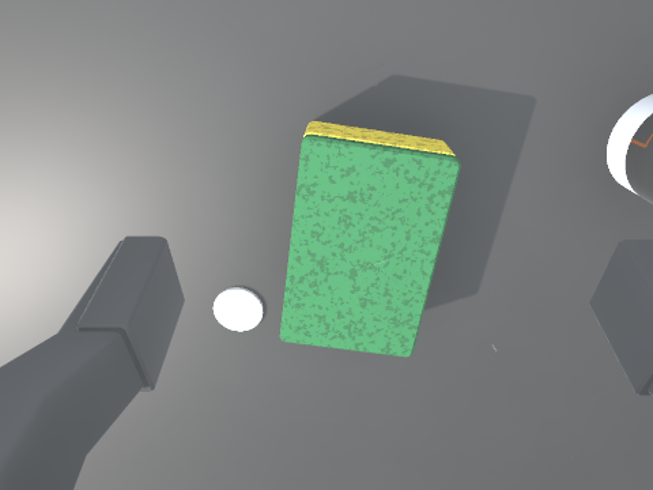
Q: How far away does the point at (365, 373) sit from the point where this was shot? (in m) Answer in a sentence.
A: The camera sees the point at (365, 373) at a depth of 0.252 m.
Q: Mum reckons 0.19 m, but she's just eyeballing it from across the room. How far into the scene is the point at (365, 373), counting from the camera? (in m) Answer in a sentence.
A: Seen from the camera, the point at (365, 373) lies at a depth of 0.252 m.
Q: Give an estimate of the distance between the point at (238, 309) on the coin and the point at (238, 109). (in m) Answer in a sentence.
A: The direct distance between the point at (238, 309) on the coin and the point at (238, 109) works out to 0.094 m.
